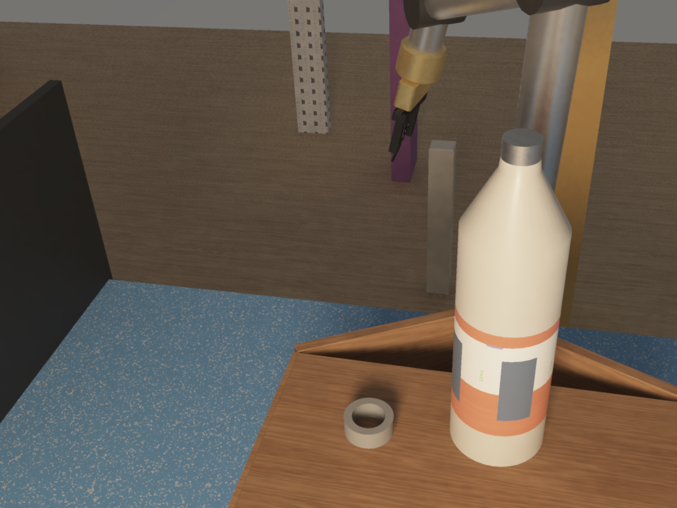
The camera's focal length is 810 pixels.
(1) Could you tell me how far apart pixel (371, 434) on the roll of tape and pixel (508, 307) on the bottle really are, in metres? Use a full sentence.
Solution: Measured point to point, pixel (371, 434) on the roll of tape and pixel (508, 307) on the bottle are 0.201m apart.
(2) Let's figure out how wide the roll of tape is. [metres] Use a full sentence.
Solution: The width across the roll of tape works out to 0.046m.
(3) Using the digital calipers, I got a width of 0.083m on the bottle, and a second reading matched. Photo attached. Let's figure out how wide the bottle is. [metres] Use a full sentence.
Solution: The true width of the bottle is 0.083m.
